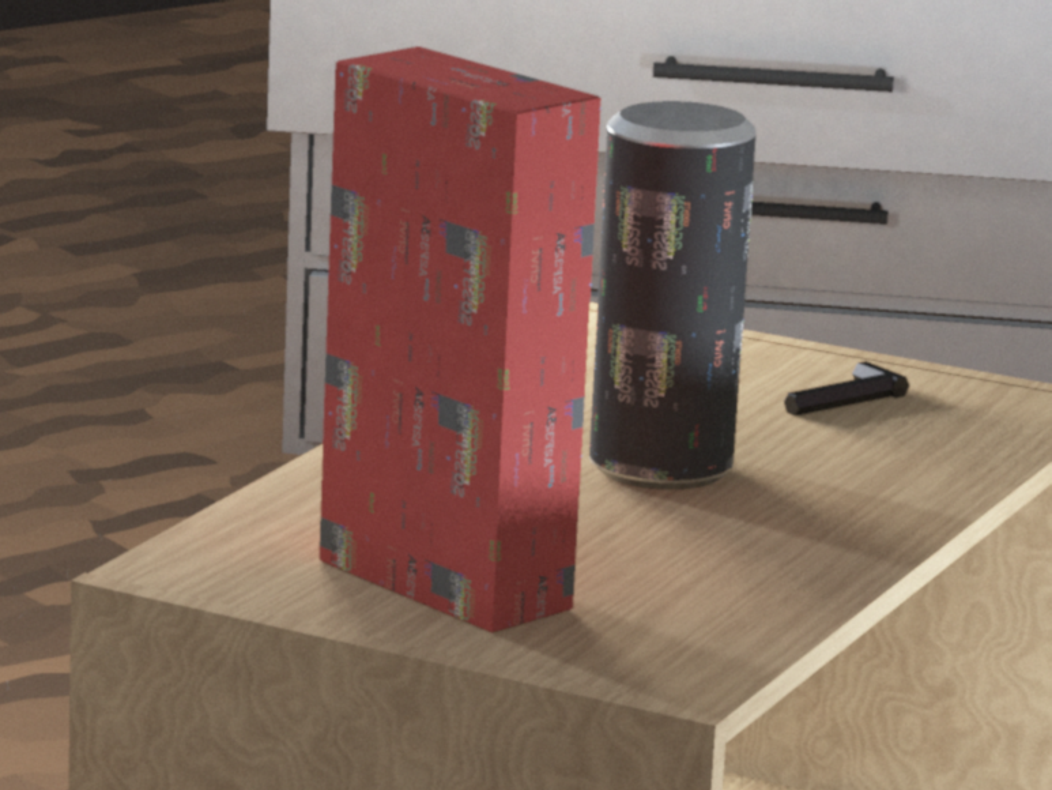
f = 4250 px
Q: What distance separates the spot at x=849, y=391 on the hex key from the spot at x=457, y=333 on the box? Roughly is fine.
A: The spot at x=849, y=391 on the hex key and the spot at x=457, y=333 on the box are 1 foot apart.
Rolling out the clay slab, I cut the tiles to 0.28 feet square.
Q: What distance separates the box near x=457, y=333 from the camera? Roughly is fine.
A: Seen from the camera, the box near x=457, y=333 lies at a depth of 5 feet.
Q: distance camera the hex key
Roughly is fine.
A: Relative to the camera, the hex key sits at a depth of 5 feet.
